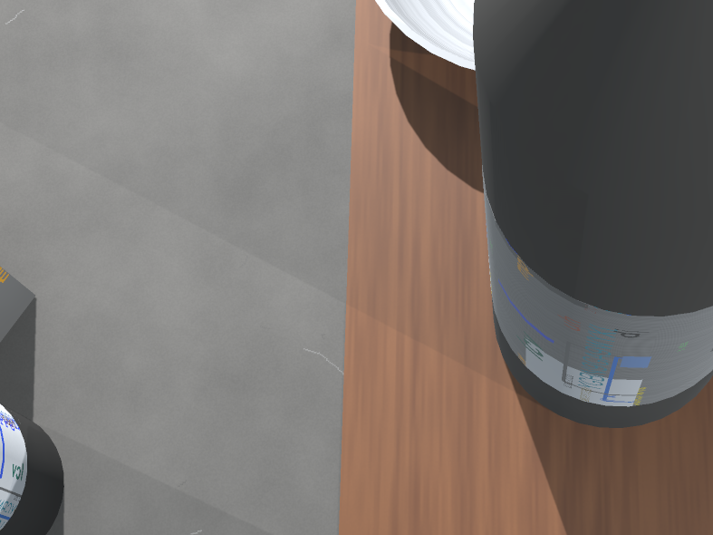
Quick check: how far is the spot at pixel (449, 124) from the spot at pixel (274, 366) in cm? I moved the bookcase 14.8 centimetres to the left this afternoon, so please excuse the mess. 11.8 centimetres.
